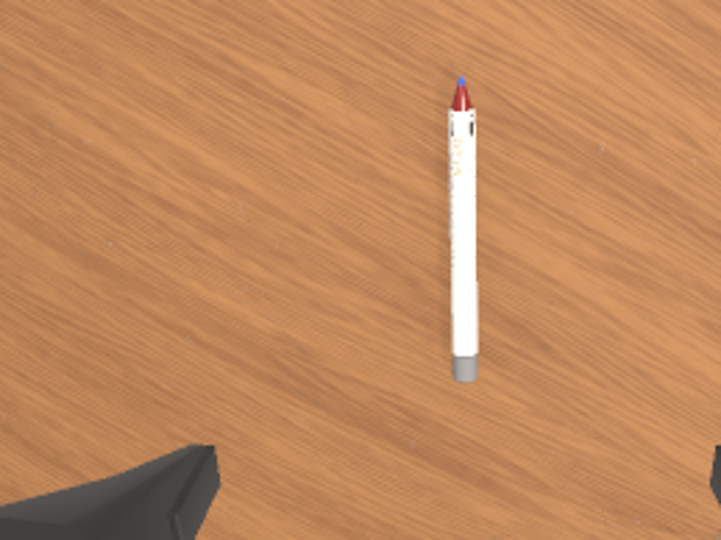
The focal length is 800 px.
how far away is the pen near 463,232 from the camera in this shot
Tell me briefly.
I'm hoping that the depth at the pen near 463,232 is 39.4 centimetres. Depth: 29.3 centimetres.
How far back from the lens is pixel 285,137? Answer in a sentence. That's 30.2 centimetres.
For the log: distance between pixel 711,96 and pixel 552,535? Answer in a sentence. It comes to 20.1 centimetres.
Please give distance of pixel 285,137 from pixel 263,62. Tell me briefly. Around 3 centimetres, point to point.
